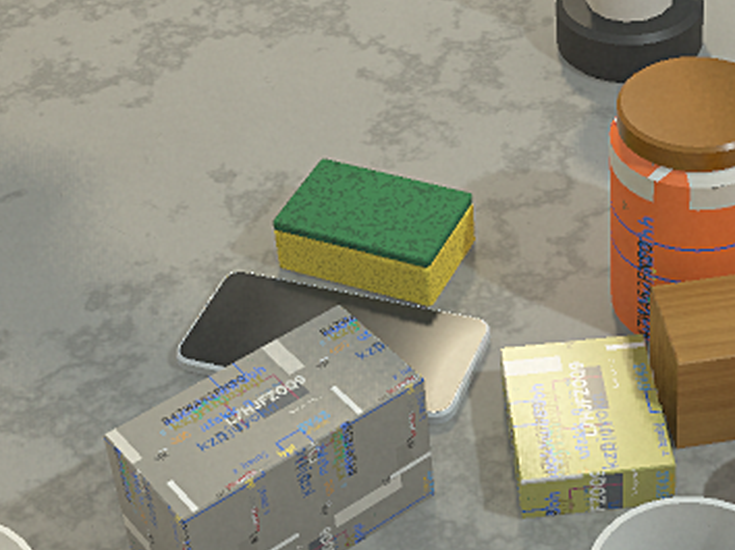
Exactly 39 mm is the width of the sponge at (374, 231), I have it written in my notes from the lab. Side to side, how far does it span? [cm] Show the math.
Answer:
Actual span ≈ 3.9 cm (from the question)
So the width is 3.9 cm.
